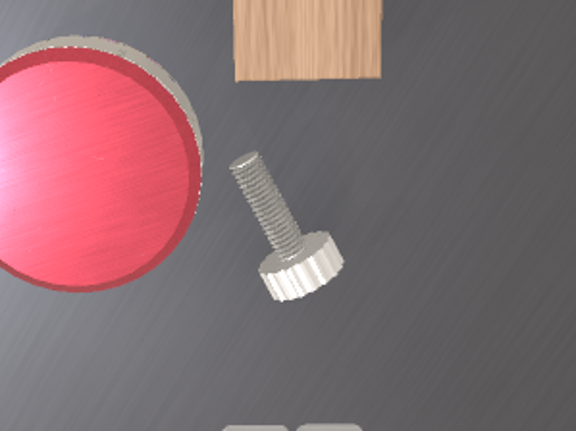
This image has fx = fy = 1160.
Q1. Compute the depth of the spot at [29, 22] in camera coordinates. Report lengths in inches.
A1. Its depth is about 15.8 in.

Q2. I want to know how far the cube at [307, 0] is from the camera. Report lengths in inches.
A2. That's 14.1 in.

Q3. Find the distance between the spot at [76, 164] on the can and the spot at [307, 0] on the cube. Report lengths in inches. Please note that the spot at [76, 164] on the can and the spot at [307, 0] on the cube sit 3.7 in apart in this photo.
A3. Straight line: 3.7 in.

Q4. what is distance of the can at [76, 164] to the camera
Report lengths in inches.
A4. 15.1 in from the camera.

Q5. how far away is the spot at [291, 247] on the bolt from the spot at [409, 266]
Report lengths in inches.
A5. 2 in

